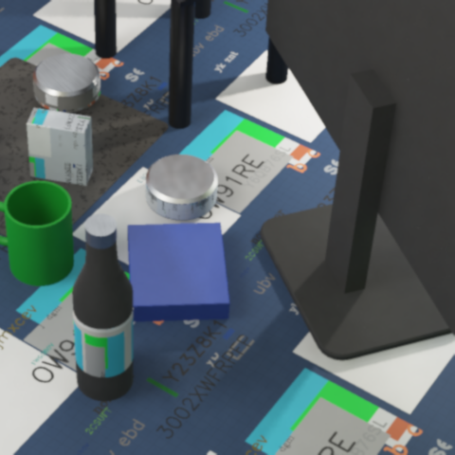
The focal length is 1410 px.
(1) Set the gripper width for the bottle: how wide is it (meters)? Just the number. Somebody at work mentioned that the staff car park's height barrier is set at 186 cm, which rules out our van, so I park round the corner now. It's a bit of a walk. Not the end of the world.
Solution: 0.06
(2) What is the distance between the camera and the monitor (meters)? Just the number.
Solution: 1.44
